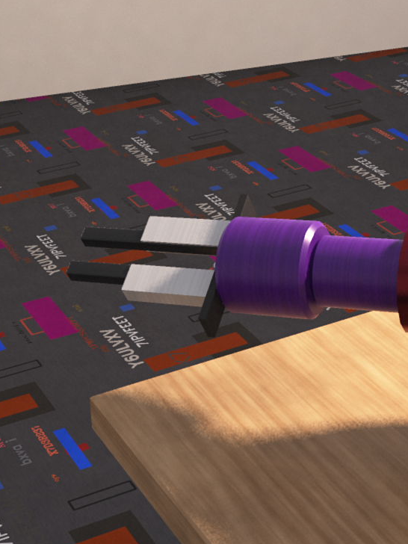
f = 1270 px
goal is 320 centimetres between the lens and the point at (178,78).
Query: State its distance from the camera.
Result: Roughly 352.5 centimetres.
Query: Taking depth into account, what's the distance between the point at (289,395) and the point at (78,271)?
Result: Looks like 17.4 centimetres.
